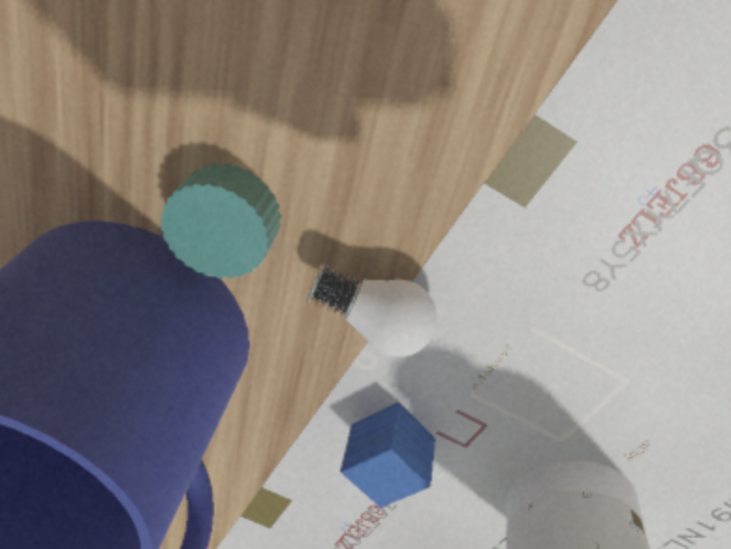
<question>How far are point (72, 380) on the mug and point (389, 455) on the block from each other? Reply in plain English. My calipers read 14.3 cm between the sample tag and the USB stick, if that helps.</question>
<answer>Somewhere around 10.9 cm.</answer>
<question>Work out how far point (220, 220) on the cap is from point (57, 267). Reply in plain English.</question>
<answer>My estimate is 5 cm.</answer>
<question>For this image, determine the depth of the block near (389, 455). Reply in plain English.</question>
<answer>Looks like 23.1 cm.</answer>
